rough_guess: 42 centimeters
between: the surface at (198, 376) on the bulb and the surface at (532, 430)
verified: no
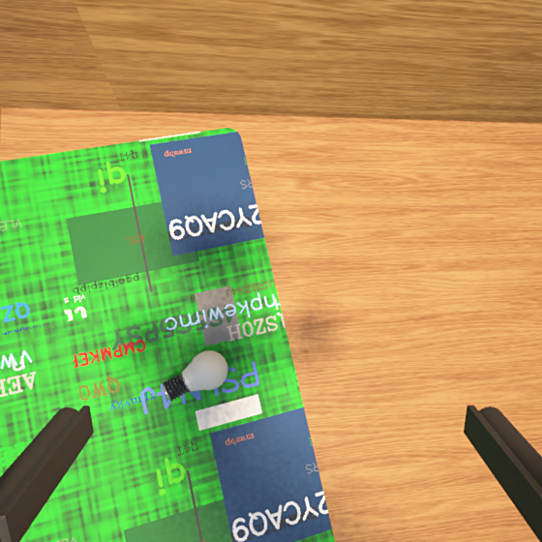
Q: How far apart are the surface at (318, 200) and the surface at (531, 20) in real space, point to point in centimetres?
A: Looks like 59 centimeters.
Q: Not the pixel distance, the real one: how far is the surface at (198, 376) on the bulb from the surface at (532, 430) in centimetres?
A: The distance is about 31 centimeters.
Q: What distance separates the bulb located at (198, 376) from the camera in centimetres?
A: Roughly 30 centimeters.
